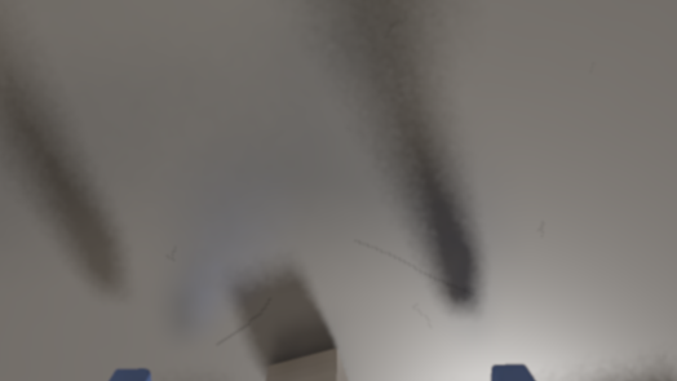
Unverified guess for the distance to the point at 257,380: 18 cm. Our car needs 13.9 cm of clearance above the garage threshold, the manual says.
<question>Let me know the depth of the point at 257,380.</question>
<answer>15.4 cm, roughly.</answer>
